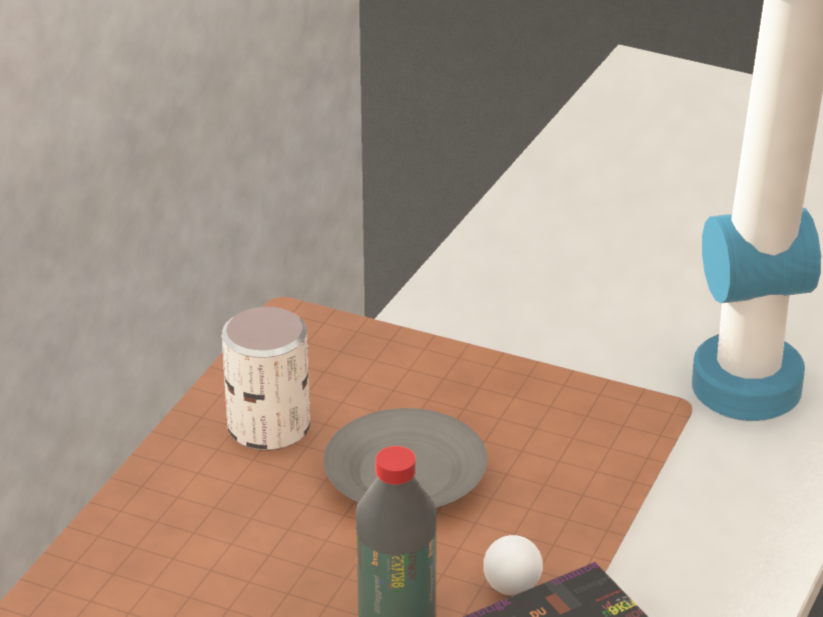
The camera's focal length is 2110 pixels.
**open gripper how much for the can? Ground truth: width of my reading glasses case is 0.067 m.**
~0.07 m

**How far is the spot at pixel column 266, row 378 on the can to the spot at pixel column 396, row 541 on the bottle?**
~0.28 m

